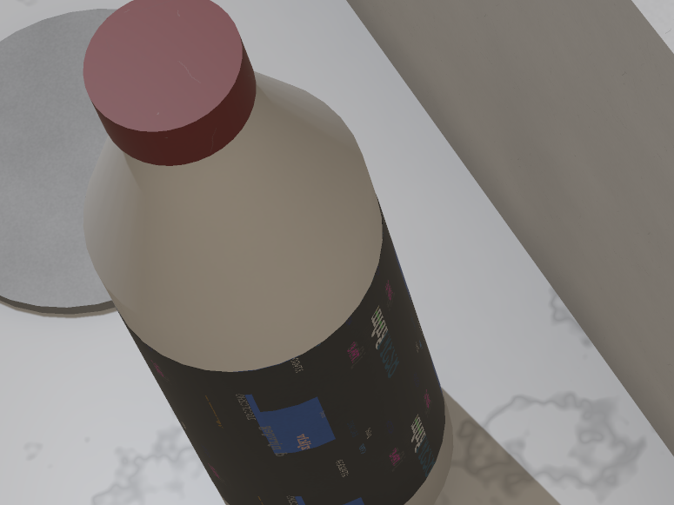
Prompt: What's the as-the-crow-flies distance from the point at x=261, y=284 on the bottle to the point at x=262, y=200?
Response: Roughly 1.9 cm in a straight line.

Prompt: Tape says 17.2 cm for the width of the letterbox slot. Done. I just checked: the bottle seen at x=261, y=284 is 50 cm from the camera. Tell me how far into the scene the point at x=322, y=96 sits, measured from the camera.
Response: Depth: 66.6 cm.

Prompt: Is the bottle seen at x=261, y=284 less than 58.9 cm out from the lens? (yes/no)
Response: yes

